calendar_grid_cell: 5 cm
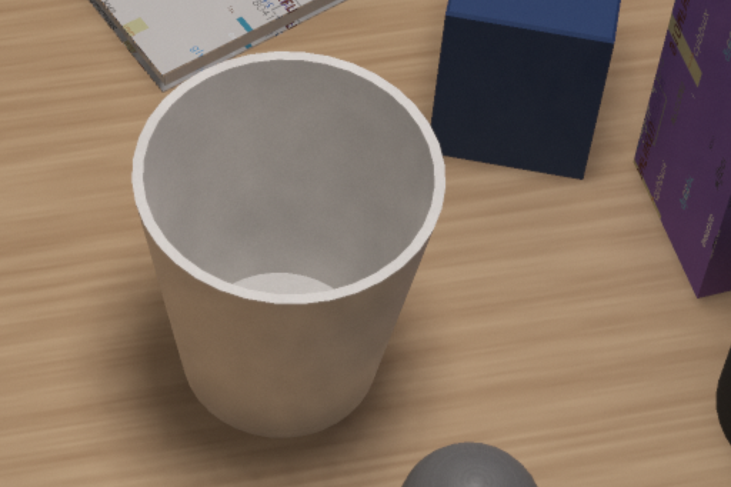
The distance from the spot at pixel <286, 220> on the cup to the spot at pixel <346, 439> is 7 cm.
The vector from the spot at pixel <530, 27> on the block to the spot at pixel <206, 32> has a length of 13 cm.
